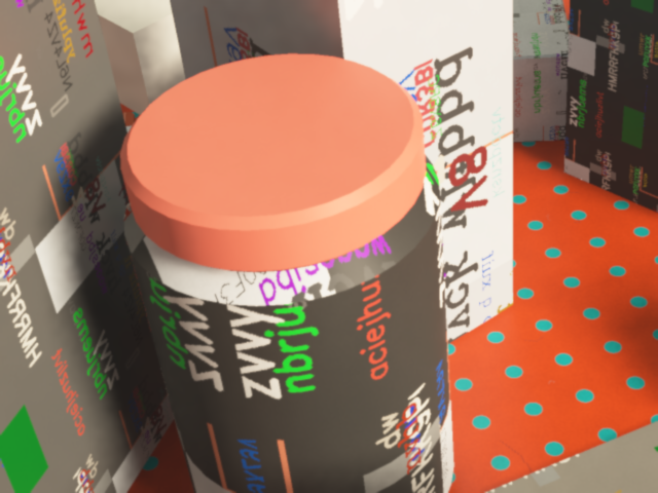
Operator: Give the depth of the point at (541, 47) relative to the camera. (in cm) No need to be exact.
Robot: Close to 44 cm.
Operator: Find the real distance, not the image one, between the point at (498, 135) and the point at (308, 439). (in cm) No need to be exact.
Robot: It comes to 12 cm.
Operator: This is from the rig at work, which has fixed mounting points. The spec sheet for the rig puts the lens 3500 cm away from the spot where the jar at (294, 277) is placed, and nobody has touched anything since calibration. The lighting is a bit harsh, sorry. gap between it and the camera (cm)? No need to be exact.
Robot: About 25 cm, going by the photo. Is 3500 cm a typo?
